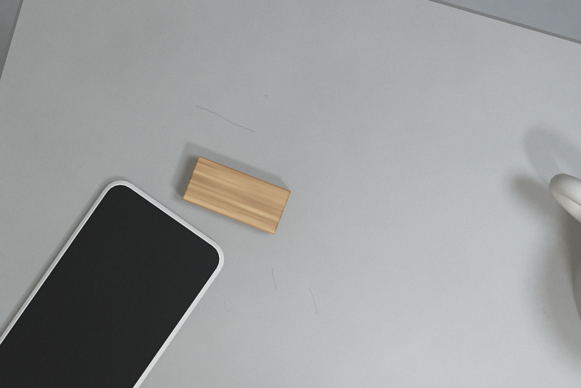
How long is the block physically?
roughly 1.8 inches

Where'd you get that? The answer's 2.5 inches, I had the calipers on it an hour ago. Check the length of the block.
2.5 inches

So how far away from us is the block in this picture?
roughly 38.1 inches

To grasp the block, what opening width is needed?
roughly 1.2 inches

